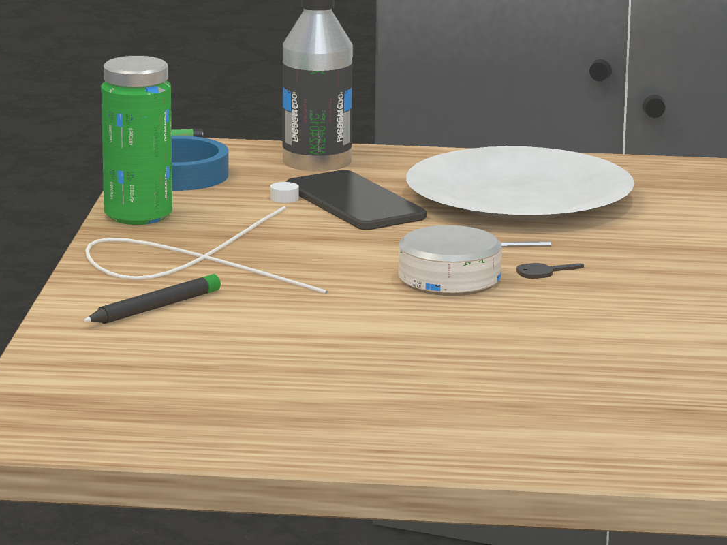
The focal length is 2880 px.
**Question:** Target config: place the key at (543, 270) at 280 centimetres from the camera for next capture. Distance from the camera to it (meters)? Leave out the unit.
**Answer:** 2.4

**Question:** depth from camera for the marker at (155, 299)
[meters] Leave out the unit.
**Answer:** 2.3

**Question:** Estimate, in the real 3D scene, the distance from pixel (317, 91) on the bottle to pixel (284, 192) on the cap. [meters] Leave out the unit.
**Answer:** 0.12

